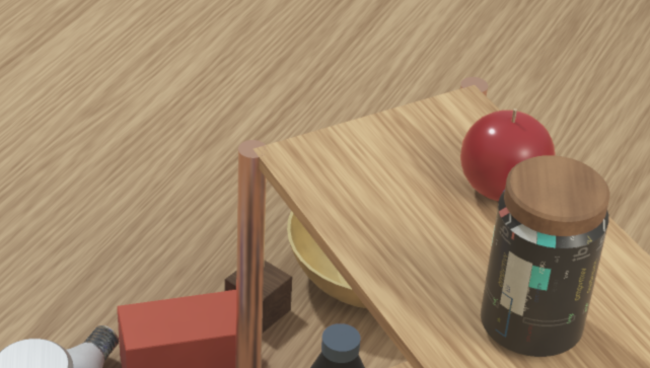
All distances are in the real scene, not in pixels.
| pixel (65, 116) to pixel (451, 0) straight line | 52.2 cm |
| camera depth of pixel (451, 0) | 179.8 cm |
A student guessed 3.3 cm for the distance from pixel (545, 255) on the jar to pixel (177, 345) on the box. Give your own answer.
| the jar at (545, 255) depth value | 83.8 cm |
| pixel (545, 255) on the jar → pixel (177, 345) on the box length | 47.7 cm |
